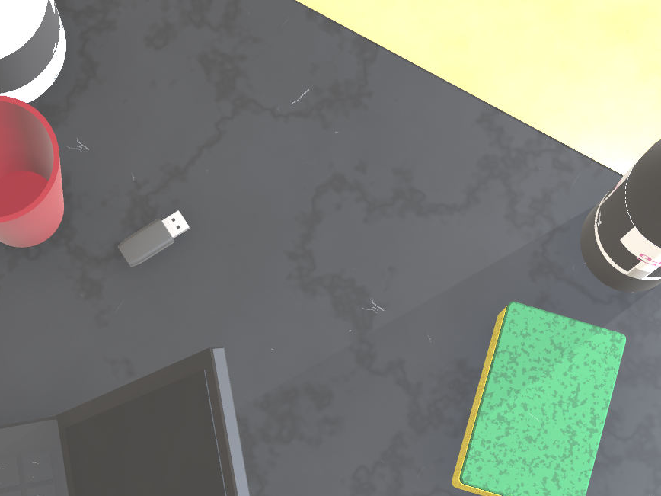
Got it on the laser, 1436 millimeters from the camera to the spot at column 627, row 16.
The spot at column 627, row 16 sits 1436 millimeters from the camera.
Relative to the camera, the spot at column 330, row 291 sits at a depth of 821 millimeters.
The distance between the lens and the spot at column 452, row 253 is 829 millimeters.
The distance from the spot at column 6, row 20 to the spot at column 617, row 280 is 334 millimeters.
